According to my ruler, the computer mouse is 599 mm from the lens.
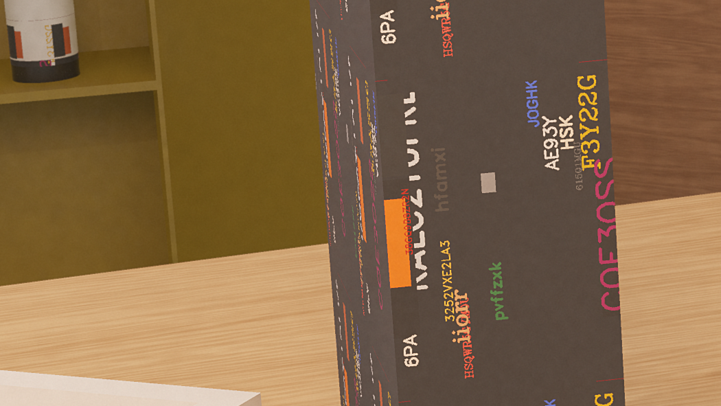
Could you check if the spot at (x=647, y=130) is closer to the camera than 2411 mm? no
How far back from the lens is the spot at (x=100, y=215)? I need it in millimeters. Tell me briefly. The depth of the spot at (x=100, y=215) is 2707 mm.
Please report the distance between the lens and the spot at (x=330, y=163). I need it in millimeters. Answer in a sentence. In camera coordinates, the spot at (x=330, y=163) has a depth of 822 mm.
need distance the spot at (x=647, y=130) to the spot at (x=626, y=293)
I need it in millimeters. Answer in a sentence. The vector from the spot at (x=647, y=130) to the spot at (x=626, y=293) has a length of 2393 mm.
